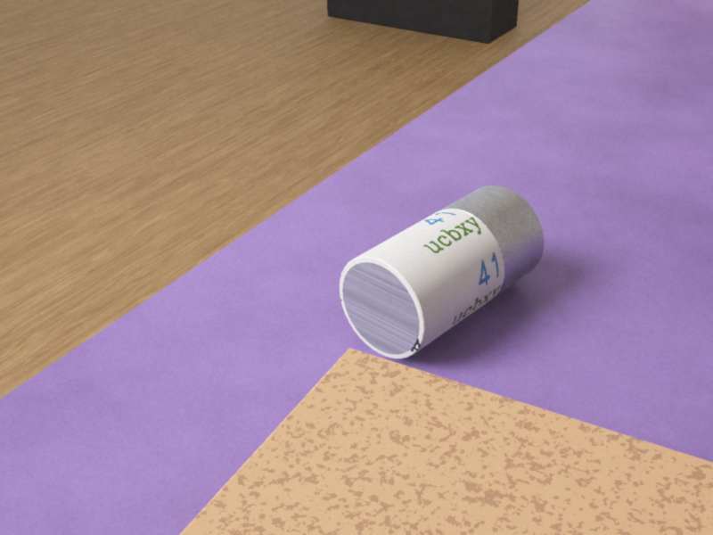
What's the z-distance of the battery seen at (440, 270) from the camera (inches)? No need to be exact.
8 inches.
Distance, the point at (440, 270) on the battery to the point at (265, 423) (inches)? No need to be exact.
2 inches.
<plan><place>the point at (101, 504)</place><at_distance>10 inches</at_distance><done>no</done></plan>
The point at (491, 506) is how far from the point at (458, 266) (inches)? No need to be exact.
3 inches.
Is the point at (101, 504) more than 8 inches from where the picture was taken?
No.
